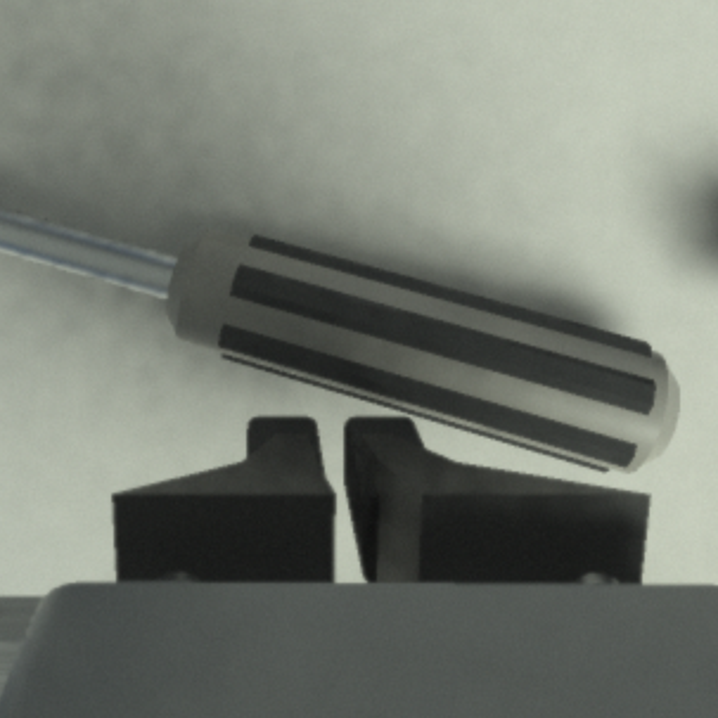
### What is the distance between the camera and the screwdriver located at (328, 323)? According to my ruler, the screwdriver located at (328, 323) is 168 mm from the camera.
168 mm.

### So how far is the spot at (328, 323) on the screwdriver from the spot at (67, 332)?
Approximately 71 mm.

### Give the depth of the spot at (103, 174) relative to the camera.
Approximately 190 mm.

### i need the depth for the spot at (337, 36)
Approximately 184 mm.

